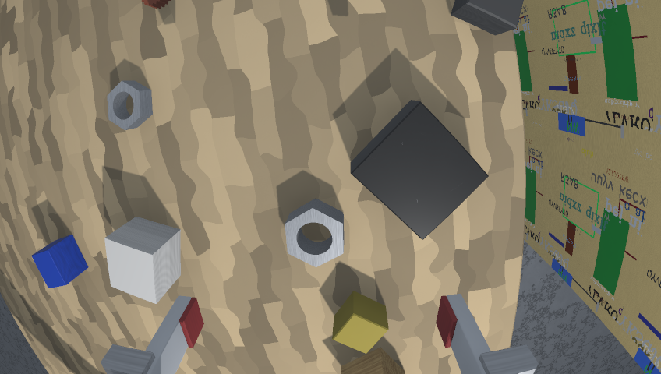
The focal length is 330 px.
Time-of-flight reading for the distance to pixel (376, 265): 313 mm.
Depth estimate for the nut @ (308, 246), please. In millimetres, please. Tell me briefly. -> Depth: 296 mm.
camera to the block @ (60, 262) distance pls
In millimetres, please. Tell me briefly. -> The depth is 300 mm.
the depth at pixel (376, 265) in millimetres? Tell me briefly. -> The answer is 313 mm.
